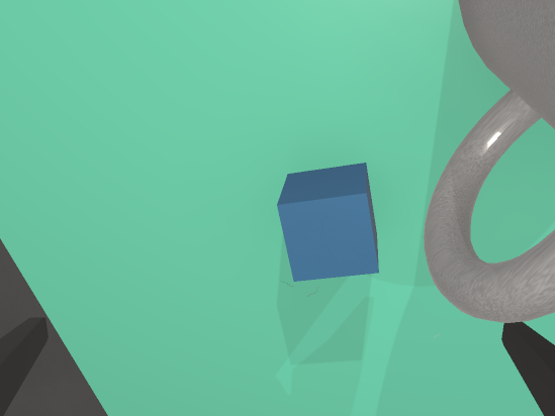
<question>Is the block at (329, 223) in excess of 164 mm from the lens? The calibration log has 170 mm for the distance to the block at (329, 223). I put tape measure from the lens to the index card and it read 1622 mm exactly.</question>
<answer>Yes</answer>
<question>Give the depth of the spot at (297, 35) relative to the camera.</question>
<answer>Approximately 175 mm</answer>
